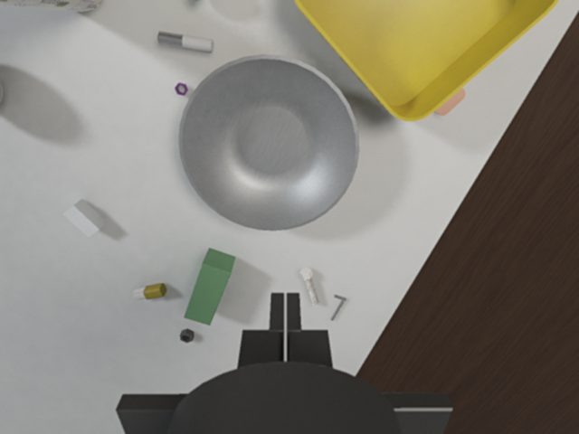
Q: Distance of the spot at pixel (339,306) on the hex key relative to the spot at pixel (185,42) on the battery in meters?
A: 0.322 m
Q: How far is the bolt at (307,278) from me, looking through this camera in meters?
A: 0.392 m
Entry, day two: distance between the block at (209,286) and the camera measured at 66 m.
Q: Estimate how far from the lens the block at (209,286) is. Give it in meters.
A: I think there's been a mix-up: it looks like 0.377 m, not 66 m.
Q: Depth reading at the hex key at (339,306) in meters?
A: 0.422 m
